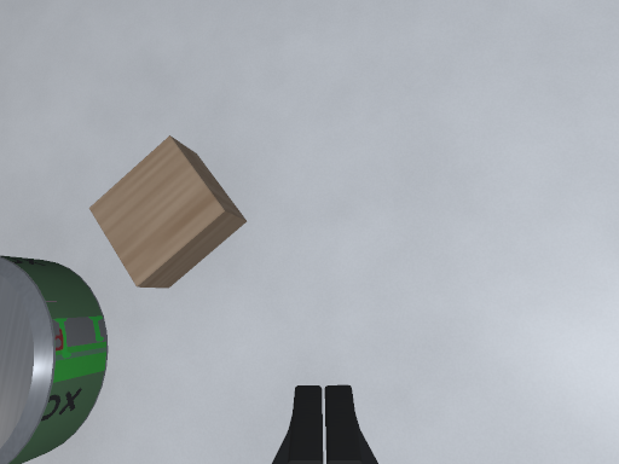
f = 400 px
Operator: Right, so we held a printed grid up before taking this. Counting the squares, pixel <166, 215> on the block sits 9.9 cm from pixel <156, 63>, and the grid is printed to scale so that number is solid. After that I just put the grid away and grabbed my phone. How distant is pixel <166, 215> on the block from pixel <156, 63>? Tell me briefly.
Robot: Straight line: 9.9 cm.
